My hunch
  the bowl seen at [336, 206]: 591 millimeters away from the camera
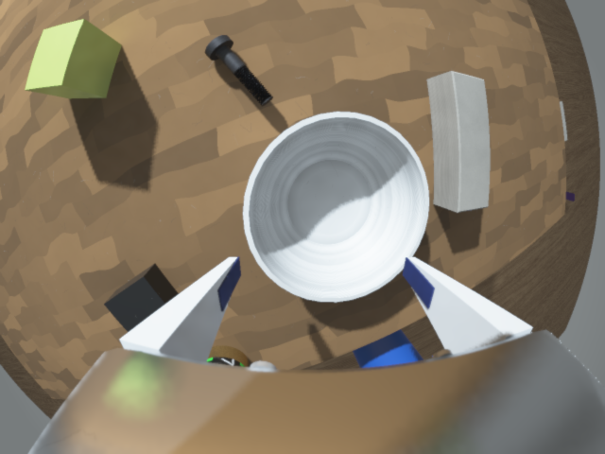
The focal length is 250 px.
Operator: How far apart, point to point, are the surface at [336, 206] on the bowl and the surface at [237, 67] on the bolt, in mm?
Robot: 115
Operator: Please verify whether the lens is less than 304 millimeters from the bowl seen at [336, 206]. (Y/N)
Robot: Y
